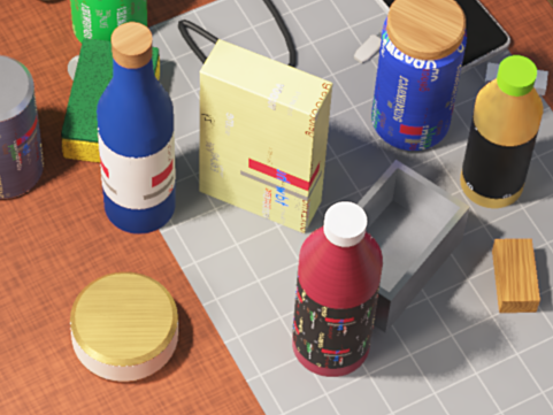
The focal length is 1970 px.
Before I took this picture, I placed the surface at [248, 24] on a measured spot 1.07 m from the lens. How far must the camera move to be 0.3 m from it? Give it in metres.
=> 0.77
